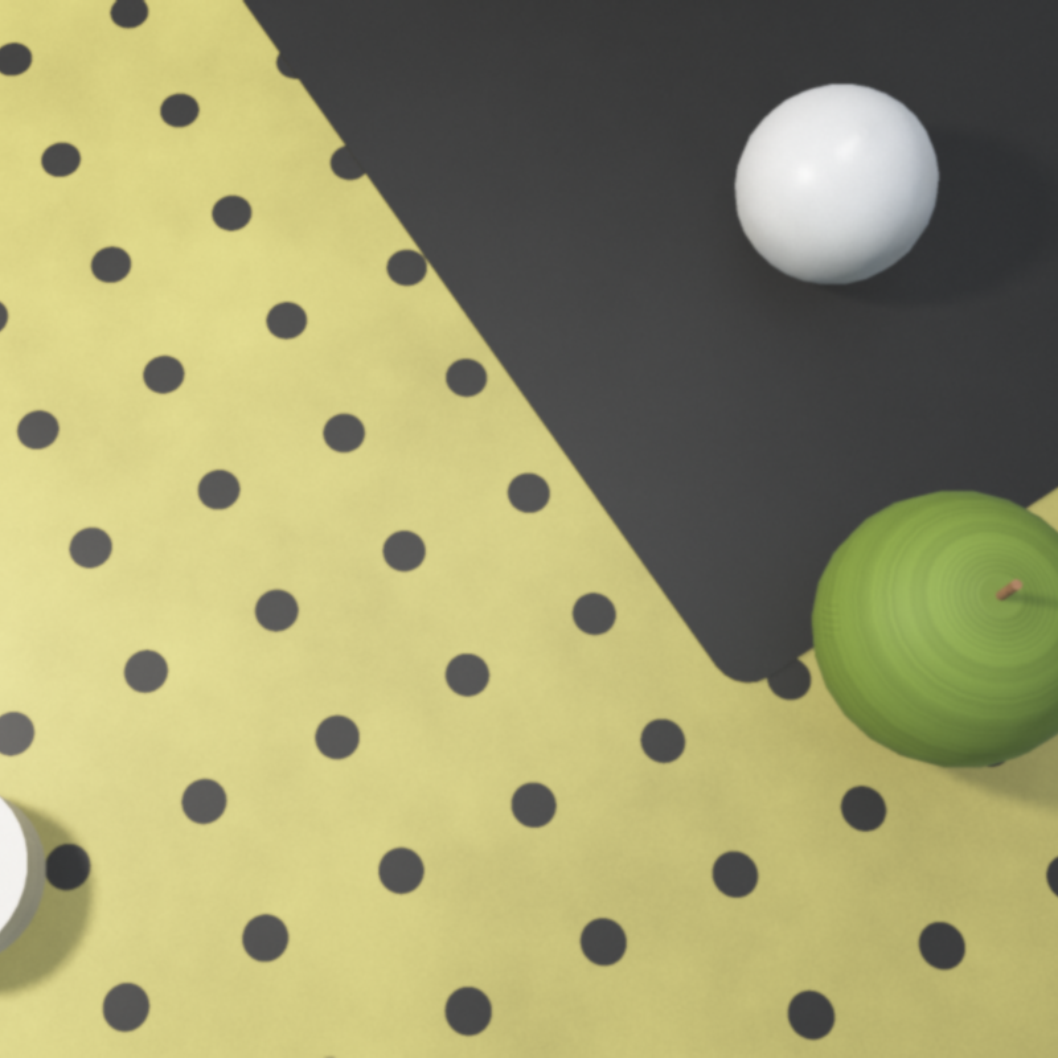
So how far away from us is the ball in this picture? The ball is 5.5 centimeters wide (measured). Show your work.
Actual span ≈ 5.5 cm (as stated)
Edges: (735, 184), (936, 184)
Apparent span = 936 - 735 = 201 px
Focal length ≈ 1570 px
Distance = focal length · actual span / apparent span = 1570 · 5.5 / 201 = 43.0 cm
